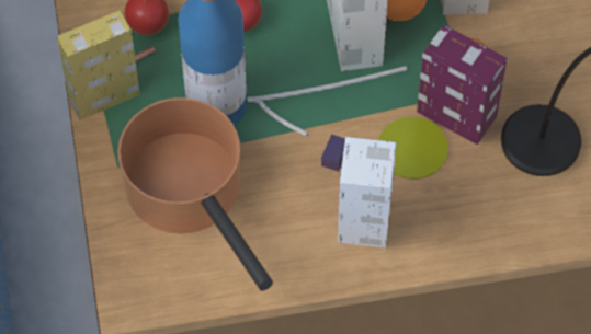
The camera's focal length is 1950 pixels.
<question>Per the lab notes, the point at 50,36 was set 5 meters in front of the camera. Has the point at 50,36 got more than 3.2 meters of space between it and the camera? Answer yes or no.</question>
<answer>yes</answer>
